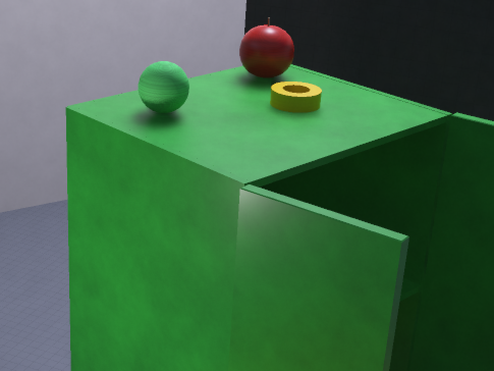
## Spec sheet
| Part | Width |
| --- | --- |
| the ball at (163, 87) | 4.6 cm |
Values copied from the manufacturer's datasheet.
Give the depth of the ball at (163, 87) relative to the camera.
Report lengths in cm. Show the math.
True span ≈ 4.6 cm (from the question)
Edges: (139, 87), (188, 87)
Apparent span = 188 − 139 = 49 px
Focal length ≈ 970 px
Distance = focal length × true span ÷ apparent span = 970 × 4.6 ÷ 49 = 91.1 cm
